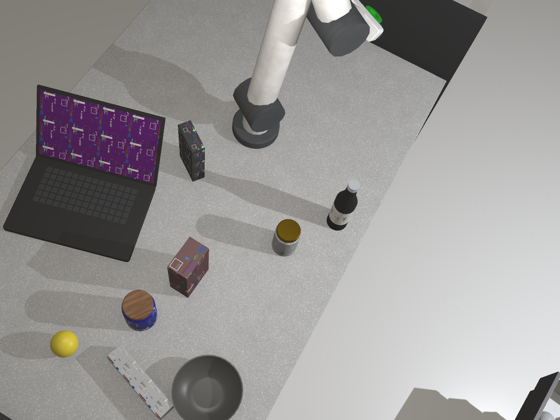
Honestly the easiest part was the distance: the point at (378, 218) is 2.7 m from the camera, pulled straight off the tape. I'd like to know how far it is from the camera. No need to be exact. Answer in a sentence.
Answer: The range from the camera to the point at (378, 218) is 2.7 m.
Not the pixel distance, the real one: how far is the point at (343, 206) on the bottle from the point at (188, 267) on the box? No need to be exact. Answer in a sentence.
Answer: The direct distance between the point at (343, 206) on the bottle and the point at (188, 267) on the box works out to 0.4 m.
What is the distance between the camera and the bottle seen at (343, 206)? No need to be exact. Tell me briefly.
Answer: The bottle seen at (343, 206) sits 1.7 m from the camera.
